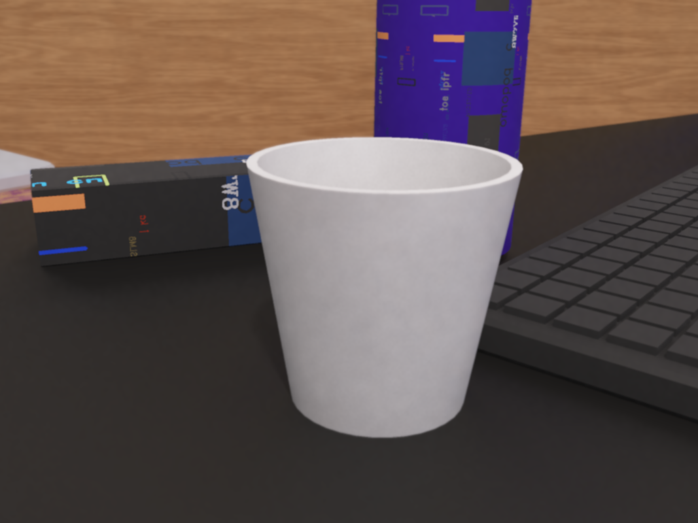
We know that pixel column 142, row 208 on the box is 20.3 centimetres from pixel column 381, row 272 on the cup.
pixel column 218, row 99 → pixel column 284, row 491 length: 294.1 centimetres
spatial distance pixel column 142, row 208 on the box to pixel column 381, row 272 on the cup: 20.3 centimetres
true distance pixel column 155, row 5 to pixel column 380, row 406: 293.8 centimetres
